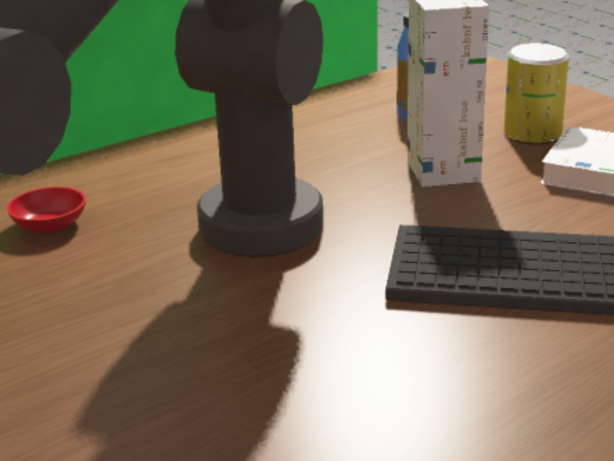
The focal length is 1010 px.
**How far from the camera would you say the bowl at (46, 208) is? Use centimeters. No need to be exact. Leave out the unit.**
111

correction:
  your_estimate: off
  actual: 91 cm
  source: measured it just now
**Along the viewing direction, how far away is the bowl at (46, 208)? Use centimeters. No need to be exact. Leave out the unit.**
91

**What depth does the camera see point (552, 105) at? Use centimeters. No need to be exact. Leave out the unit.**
99

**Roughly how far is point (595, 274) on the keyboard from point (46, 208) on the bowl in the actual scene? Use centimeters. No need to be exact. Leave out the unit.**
48

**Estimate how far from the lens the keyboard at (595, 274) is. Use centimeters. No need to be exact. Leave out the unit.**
76

